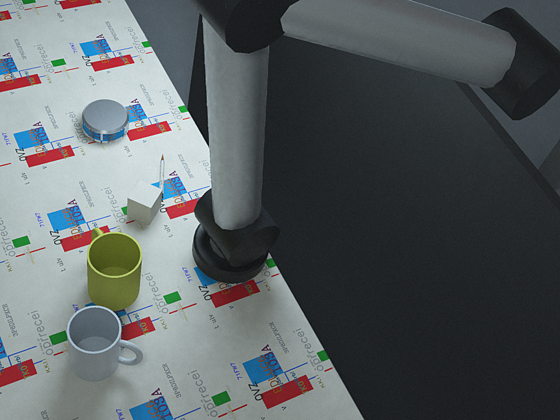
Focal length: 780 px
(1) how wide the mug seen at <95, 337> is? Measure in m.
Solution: 0.08 m
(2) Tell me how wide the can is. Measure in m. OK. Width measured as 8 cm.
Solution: 0.08 m
